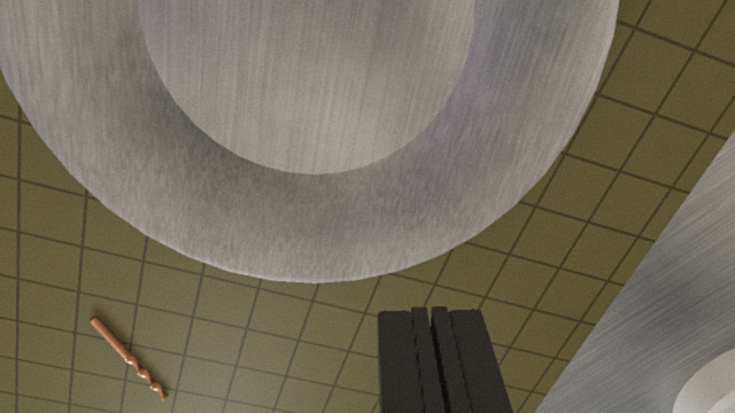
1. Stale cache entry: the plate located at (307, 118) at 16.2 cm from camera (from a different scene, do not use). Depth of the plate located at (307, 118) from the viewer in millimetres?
186 mm.
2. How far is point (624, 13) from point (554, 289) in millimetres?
119 mm.
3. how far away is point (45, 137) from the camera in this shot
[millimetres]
172 mm.
